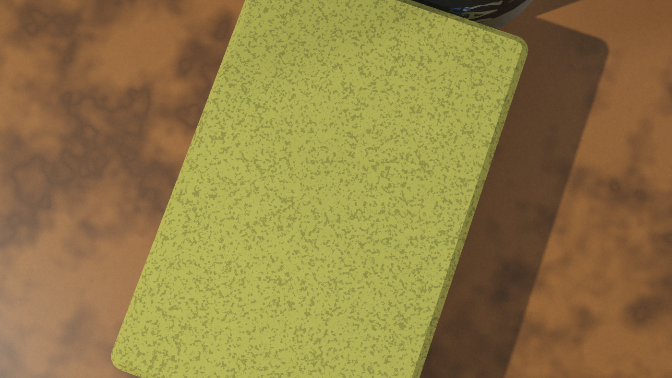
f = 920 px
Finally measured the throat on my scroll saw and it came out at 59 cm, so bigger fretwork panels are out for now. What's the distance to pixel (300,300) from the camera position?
22.4 cm

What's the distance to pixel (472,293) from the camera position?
26.3 cm

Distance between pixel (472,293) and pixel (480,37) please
7.5 cm

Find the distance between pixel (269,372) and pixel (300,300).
1.9 cm

